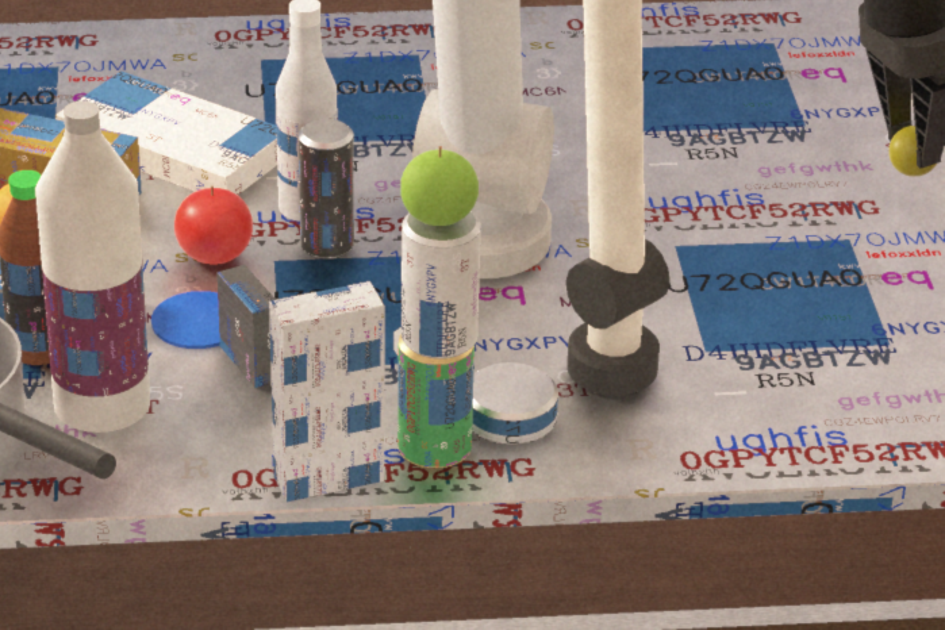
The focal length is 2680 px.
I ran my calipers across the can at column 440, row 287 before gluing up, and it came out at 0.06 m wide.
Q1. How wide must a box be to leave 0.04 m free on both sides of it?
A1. 0.14 m

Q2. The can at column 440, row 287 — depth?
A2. About 2.11 m

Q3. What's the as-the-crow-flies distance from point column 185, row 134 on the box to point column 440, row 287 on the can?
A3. About 0.56 m

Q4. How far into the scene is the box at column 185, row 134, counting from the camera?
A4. About 2.6 m

